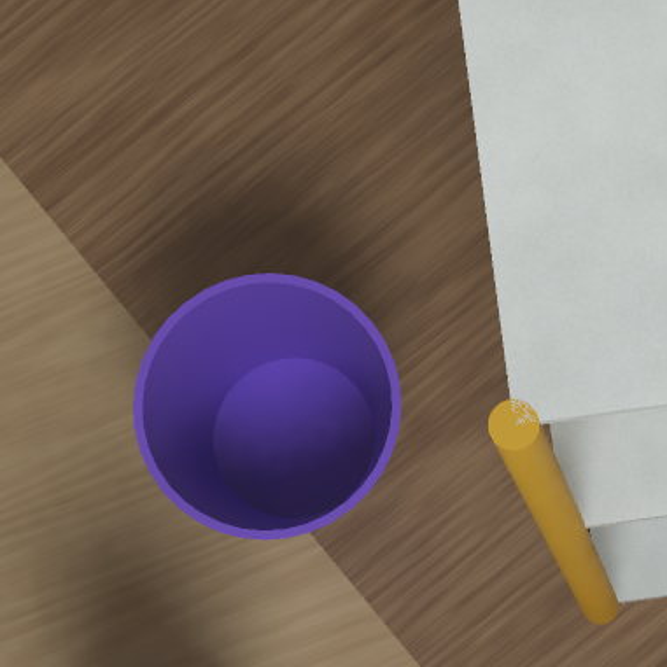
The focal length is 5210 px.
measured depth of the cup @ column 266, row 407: 1.78 meters
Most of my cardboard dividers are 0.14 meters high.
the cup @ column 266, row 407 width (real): 0.09 meters
